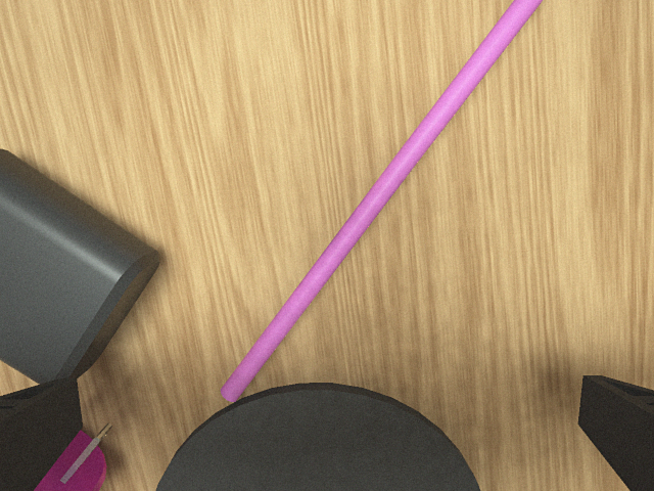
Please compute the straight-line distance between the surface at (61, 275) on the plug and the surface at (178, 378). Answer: 1.7 in
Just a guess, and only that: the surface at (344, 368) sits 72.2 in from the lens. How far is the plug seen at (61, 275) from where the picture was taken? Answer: 3.5 in
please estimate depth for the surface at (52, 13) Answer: 3.8 in
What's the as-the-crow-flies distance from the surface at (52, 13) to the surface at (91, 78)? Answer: 0.7 in
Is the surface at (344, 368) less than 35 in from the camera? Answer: Yep
